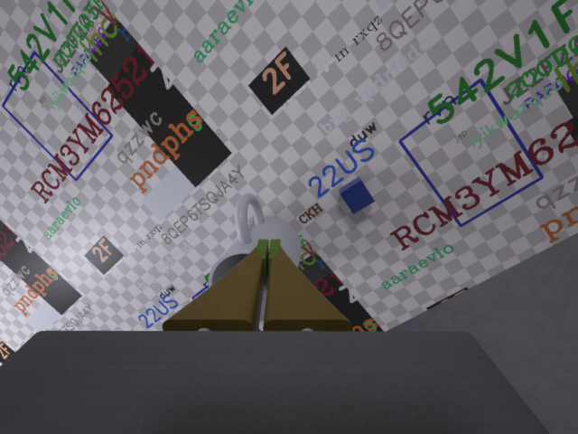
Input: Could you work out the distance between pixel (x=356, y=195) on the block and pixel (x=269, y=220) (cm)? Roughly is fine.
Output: 9
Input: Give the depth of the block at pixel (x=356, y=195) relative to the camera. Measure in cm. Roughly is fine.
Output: 24
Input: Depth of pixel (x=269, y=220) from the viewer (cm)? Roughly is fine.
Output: 27
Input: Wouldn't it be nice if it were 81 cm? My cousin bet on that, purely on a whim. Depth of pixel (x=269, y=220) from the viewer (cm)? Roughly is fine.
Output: 27
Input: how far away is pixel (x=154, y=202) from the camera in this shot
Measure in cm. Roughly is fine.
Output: 30
